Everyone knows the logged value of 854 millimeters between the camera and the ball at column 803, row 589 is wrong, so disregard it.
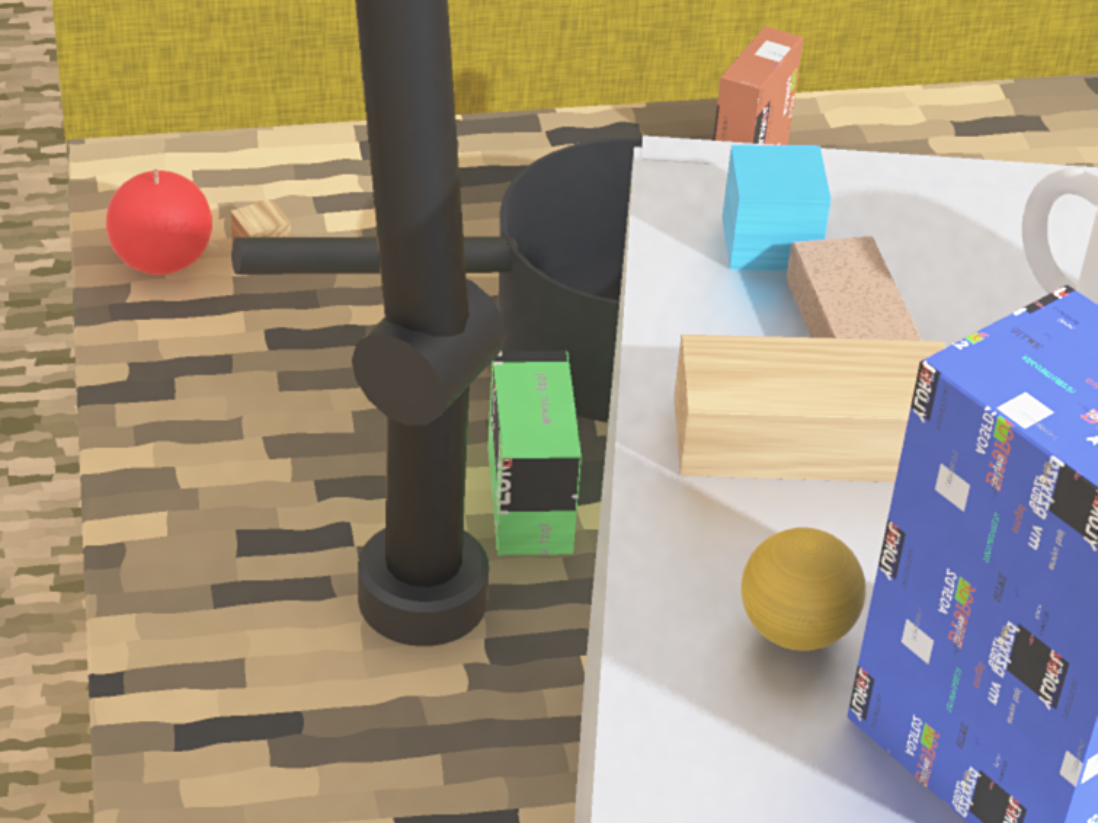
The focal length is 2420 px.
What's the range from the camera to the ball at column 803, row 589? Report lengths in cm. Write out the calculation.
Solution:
Real size: about 4.2 cm
Edges: (759, 544), (846, 632)
Apparent size = sqrt((846 - 759)^2 + (632 - 544)^2) = 124 px
Distance from the camera = focal length * real size / apparent size = 2420 * 4.2 / 124 = 82.0 cm
